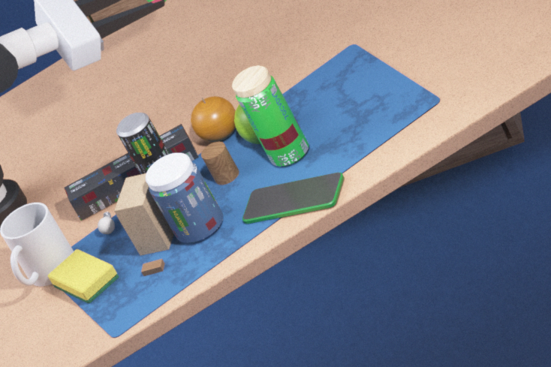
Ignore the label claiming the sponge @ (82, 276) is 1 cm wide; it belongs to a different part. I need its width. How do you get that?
Distance from the camera ≈ 438.4 cm
Endpoints: (65, 292), (101, 260)
Size in the image = √((101 - 65)² + (292 - 260)²) = 48 px
Focal length ≈ 3010 px
True size = distance from the camera × size in the image / focal length = 438.4 × 48 / 3010 = 7.0 cm
